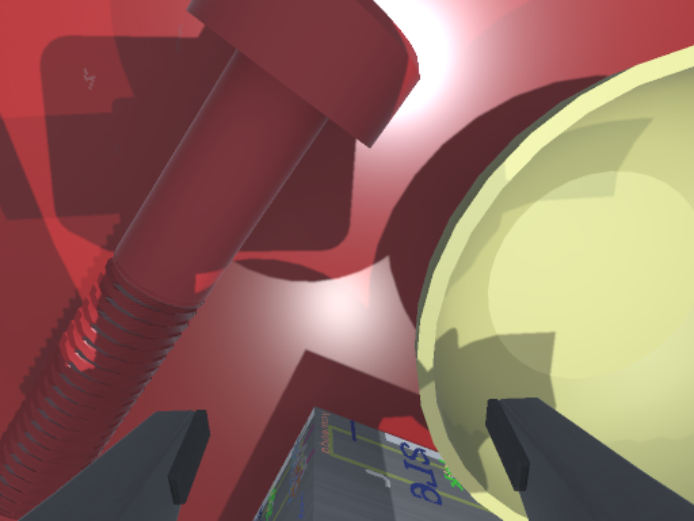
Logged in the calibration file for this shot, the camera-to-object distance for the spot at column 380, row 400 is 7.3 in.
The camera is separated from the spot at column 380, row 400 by 7.3 in.
